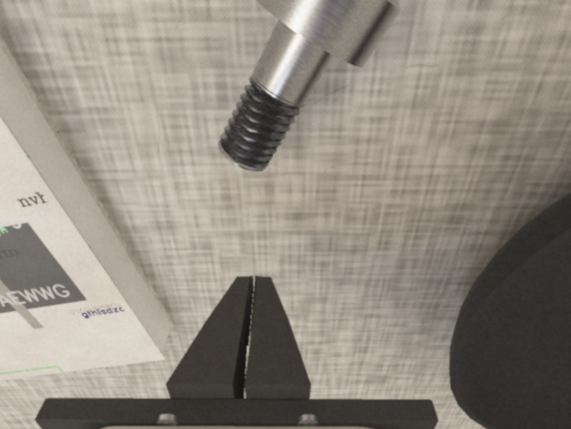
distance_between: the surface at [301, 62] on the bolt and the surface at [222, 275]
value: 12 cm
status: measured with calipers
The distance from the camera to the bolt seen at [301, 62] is 10 cm.
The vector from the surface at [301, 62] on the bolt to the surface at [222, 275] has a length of 12 cm.
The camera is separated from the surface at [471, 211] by 17 cm.
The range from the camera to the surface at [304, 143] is 15 cm.
